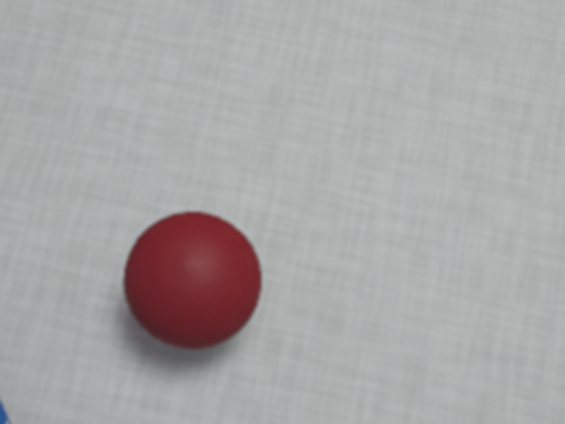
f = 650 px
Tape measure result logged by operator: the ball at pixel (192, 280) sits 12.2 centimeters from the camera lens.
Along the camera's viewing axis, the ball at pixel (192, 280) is 12.2 centimeters out.
